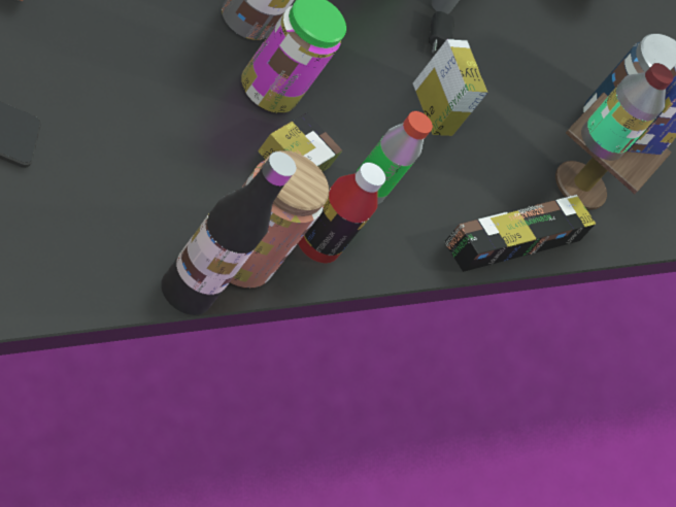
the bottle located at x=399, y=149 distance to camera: 3.01 m.
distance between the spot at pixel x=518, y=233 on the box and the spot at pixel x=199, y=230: 0.48 m.
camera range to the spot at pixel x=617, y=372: 4.26 m.
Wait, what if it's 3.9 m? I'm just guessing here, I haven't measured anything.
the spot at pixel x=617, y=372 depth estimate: 4.26 m.
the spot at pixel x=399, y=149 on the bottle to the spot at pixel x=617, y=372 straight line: 1.34 m.
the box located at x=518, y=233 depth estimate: 3.11 m.
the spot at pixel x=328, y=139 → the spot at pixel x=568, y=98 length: 0.43 m.
